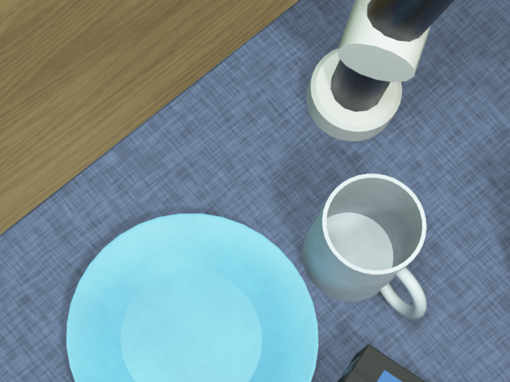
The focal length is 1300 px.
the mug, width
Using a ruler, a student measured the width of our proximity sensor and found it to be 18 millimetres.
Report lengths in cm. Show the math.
Distance from the camera ≈ 99.6 cm
Endpoints: (313, 225), (418, 252)
Size in pixels = √((418 - 313)² + (252 - 225)²) = 108 px
Physical size = distance from the camera × size in pixels / focal length = 99.6 × 108 / 1300 = 8.3 cm
